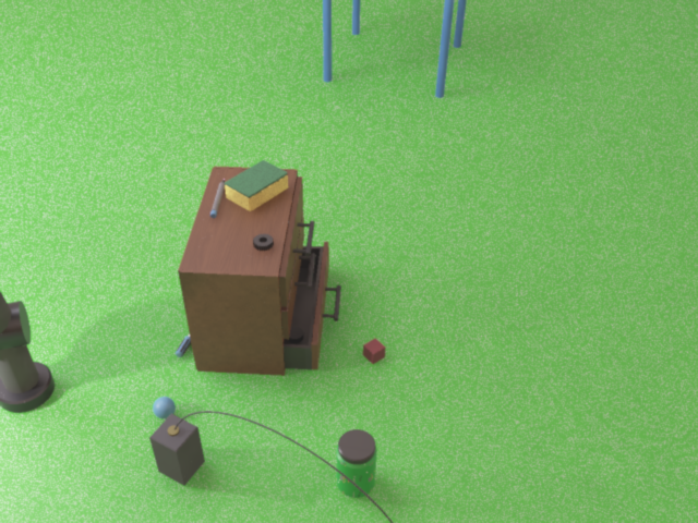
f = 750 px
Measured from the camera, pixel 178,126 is 2.3 metres away.
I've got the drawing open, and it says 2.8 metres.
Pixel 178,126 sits 2.8 metres from the camera.
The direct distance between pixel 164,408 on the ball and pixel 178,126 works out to 1.4 metres.
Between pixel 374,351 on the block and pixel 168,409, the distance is 0.5 metres.
